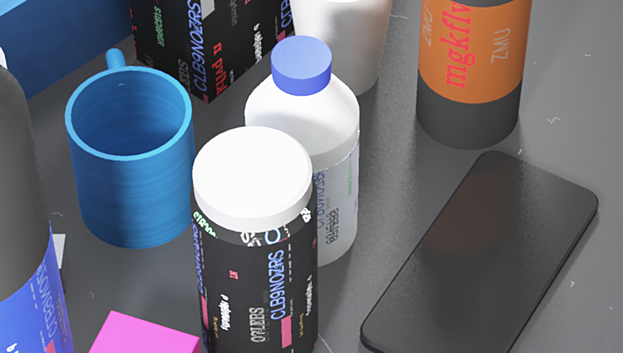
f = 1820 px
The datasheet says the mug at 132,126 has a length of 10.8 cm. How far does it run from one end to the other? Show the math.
Actual span: about 10.8 cm (given)
So the length is 10.8 cm.
